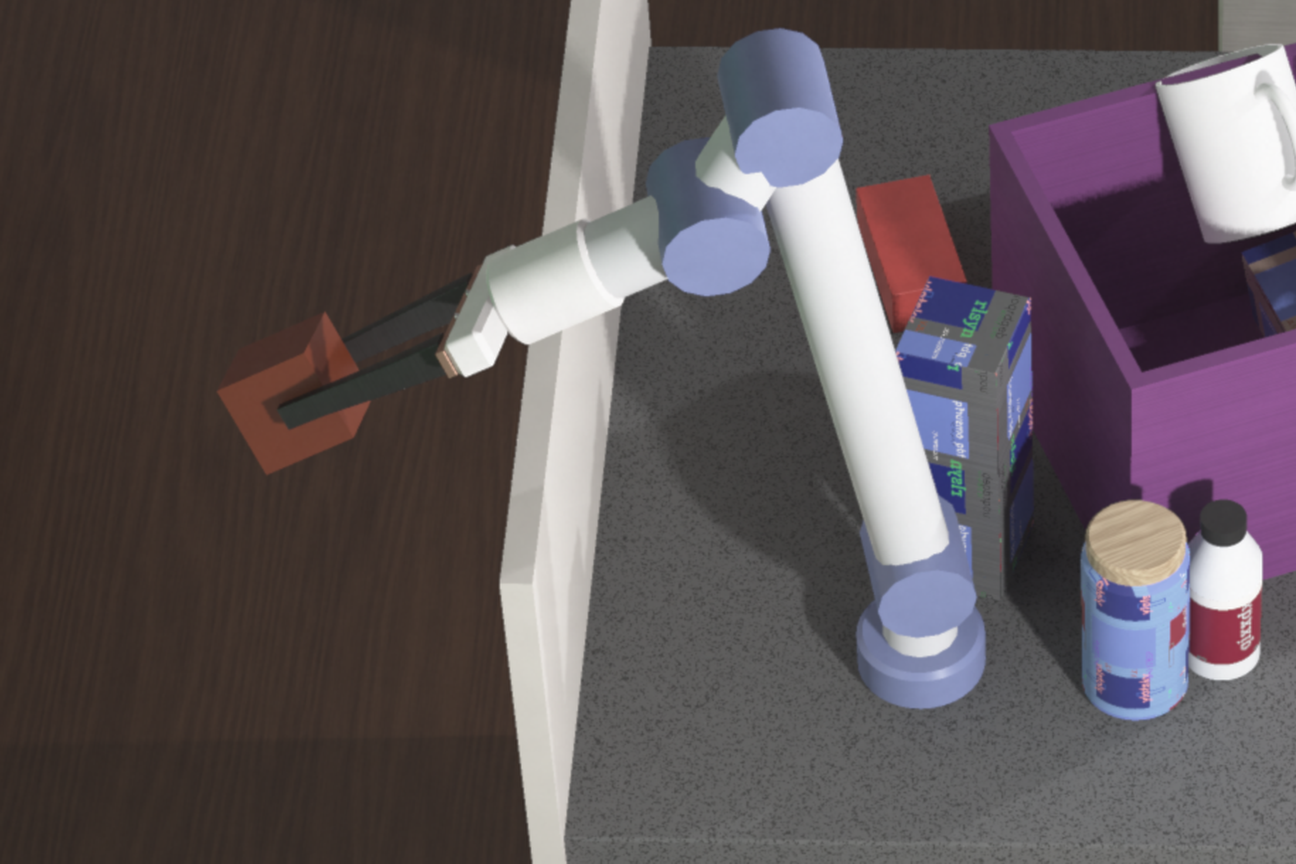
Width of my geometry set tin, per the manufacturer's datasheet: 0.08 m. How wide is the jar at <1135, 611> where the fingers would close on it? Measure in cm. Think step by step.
Depth ≈ 359.9 cm
Edges: (1082, 609), (1189, 609)
Size in pixels = 1189 - 1082 = 107 px
Focal length ≈ 5630 px
Real size = depth · size in pixels / focal length = 359.9 · 107 / 5630 = 6.8 cm
